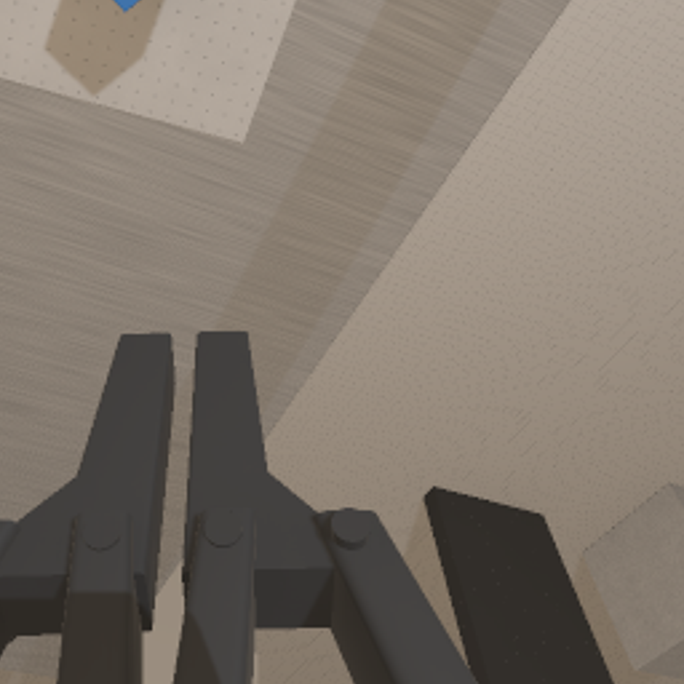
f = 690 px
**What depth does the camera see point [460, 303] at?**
171.5 cm.

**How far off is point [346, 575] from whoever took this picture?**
8.7 cm.

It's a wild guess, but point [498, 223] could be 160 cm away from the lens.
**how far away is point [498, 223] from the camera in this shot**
155.6 cm.

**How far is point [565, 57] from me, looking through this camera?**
129.1 cm.

